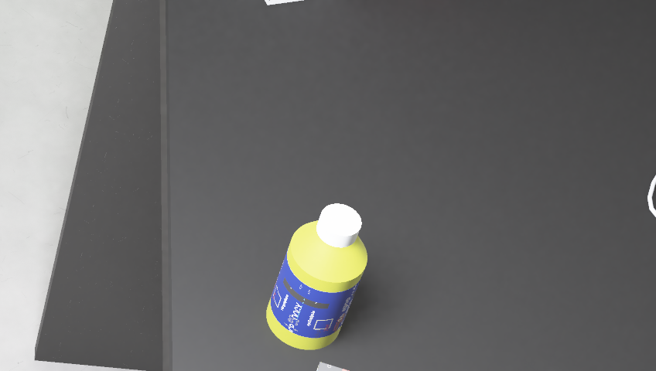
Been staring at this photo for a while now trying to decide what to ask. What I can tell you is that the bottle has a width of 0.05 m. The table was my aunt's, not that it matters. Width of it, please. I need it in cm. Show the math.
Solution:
Physical size ≈ 5.0 cm (from the question)
So the width is 5.0 cm.
